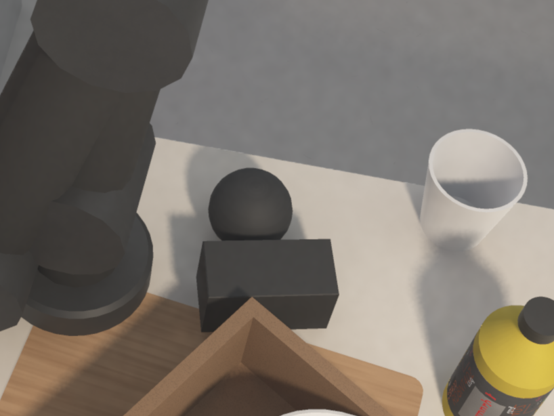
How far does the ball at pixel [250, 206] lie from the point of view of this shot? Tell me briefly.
Along the camera's viewing axis, the ball at pixel [250, 206] is 98 cm out.
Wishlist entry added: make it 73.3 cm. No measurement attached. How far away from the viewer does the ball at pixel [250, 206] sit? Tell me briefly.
The distance from the camera to the ball at pixel [250, 206] is 98 cm.
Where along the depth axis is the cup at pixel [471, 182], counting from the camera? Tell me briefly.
The camera sees the cup at pixel [471, 182] at a depth of 107.2 cm.
